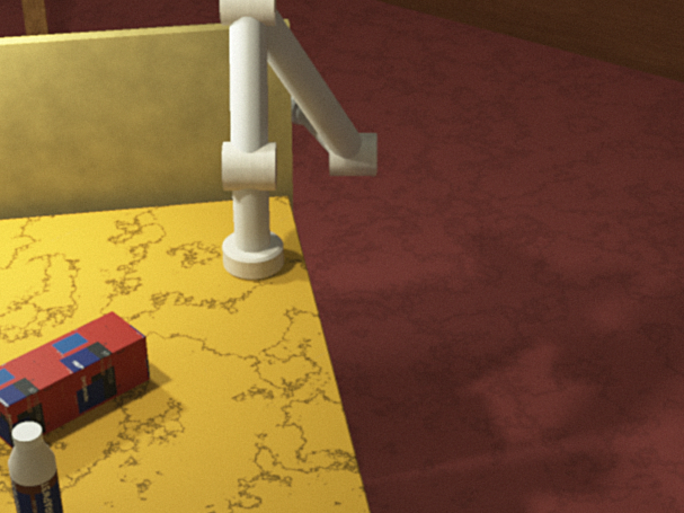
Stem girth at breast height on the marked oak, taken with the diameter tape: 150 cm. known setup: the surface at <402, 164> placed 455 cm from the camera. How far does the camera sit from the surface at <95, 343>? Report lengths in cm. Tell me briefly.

The camera is 224 cm from the surface at <95, 343>.

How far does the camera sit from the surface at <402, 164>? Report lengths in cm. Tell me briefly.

455 cm, going by the figure you gave.

